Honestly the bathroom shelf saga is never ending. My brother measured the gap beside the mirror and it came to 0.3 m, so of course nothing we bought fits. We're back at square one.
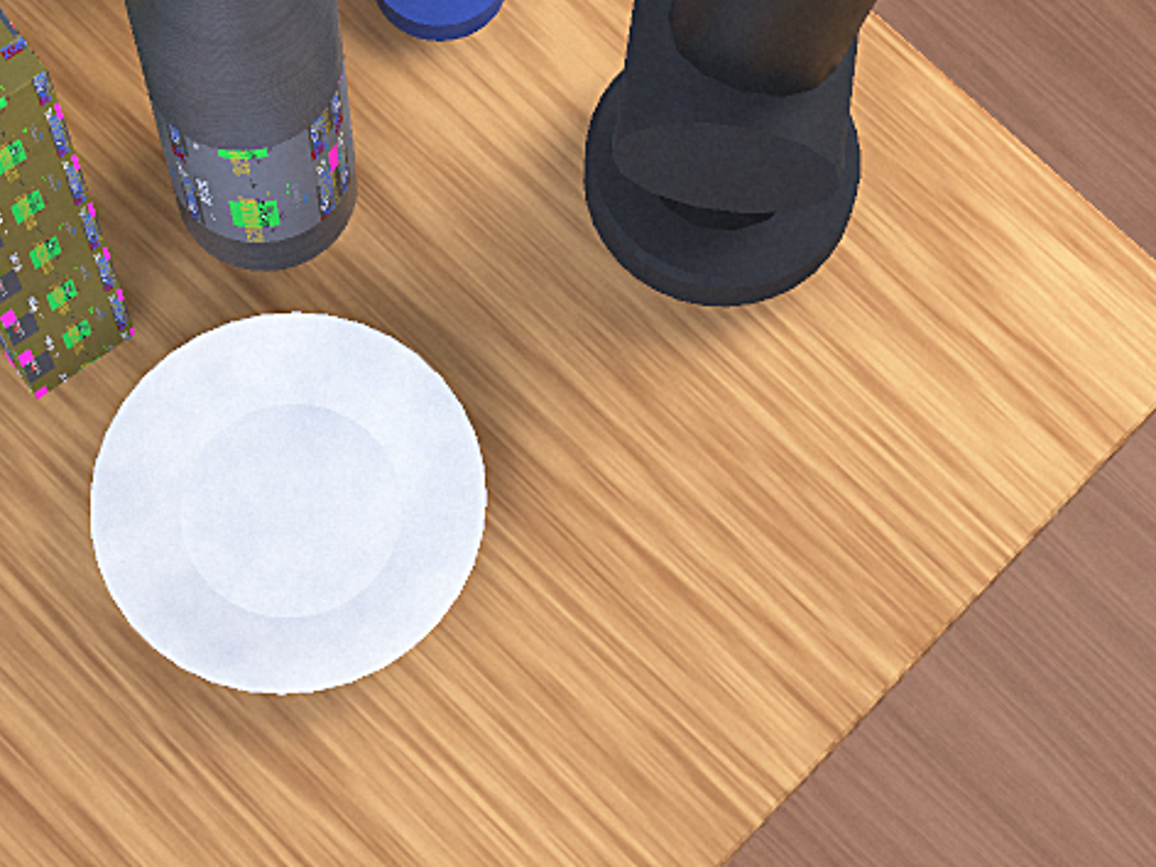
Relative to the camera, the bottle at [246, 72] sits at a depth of 1.31 m.
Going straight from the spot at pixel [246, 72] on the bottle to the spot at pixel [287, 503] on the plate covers 0.26 m.
